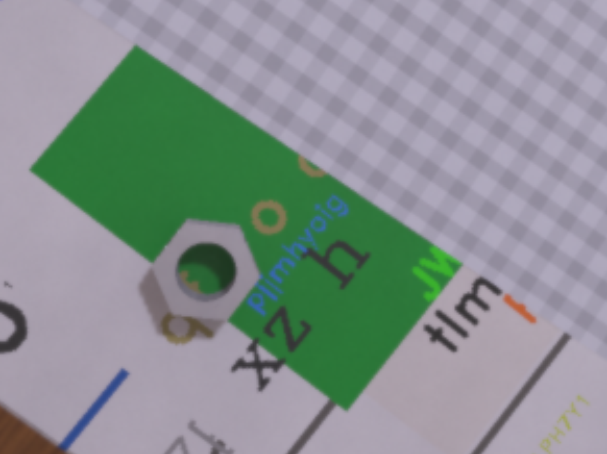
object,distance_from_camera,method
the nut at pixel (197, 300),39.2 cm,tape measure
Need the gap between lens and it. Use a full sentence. Measured from the camera, the nut at pixel (197, 300) is 39.2 cm away.
